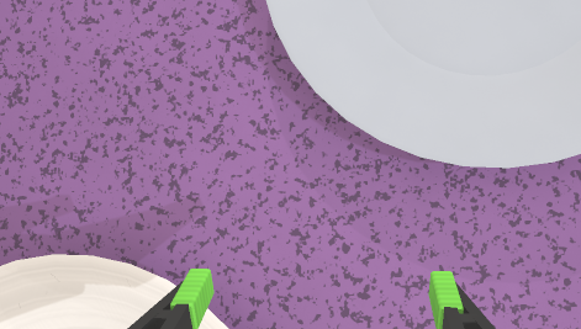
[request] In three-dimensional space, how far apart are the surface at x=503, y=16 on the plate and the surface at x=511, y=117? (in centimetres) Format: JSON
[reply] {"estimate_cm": 5.7}
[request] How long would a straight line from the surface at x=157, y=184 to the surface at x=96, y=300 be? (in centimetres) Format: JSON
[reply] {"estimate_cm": 7}
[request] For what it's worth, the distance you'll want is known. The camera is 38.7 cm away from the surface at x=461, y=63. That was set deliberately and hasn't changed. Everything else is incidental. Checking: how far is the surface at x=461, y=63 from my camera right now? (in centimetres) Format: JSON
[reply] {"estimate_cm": 38.7}
